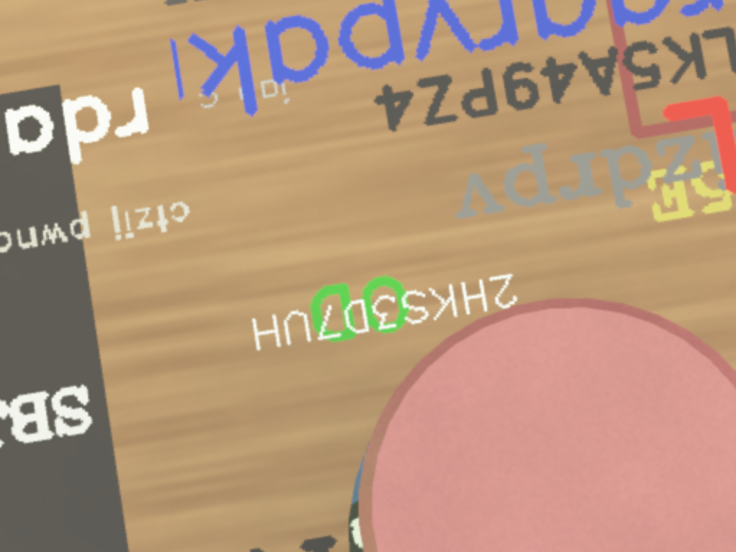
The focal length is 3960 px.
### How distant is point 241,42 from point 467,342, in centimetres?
About 18.8 cm

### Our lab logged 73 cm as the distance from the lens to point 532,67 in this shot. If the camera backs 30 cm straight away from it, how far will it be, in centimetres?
103 cm

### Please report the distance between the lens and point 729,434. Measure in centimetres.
About 55.3 cm

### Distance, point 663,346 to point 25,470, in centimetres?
About 19 cm

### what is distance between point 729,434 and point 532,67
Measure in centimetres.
About 18.9 cm

